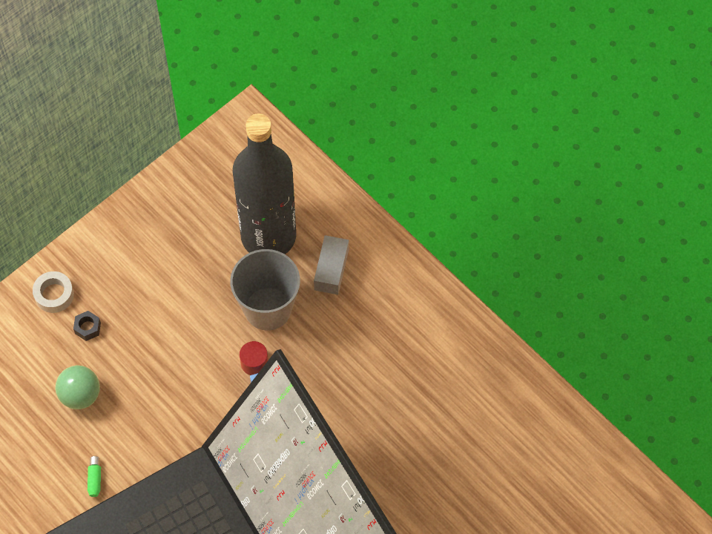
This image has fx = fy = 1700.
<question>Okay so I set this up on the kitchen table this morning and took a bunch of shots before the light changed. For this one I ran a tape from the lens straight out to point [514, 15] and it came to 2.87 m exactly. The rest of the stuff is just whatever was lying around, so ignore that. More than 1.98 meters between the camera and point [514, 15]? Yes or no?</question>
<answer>Yes.</answer>
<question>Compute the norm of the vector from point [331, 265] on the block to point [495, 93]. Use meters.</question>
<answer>Taking depth into account, point [331, 265] on the block and point [495, 93] are 0.91 meters apart.</answer>
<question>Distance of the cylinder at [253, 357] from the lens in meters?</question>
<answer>In camera coordinates, the cylinder at [253, 357] has a depth of 1.93 meters.</answer>
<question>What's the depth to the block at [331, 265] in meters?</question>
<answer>The camera depth at the block at [331, 265] is 1.98 meters.</answer>
